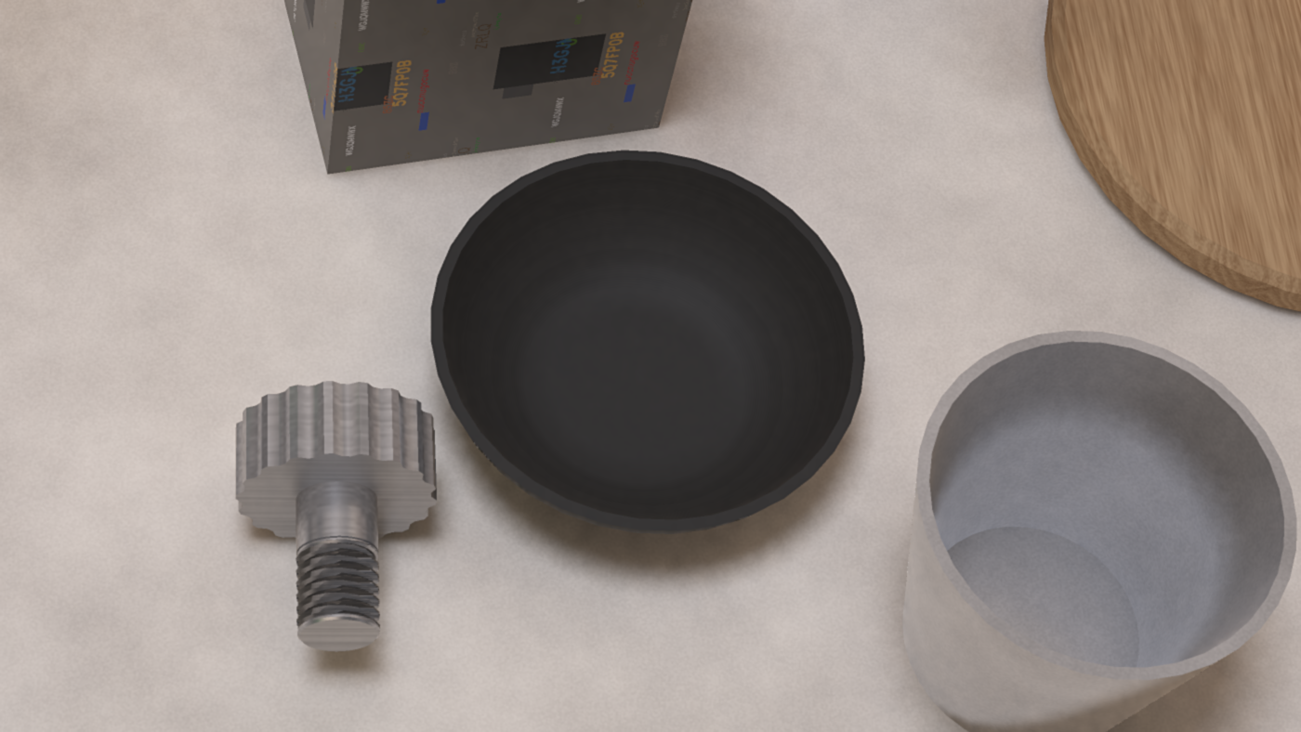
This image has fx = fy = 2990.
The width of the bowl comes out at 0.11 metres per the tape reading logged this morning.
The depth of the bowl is 0.78 metres.
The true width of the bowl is 0.11 metres.
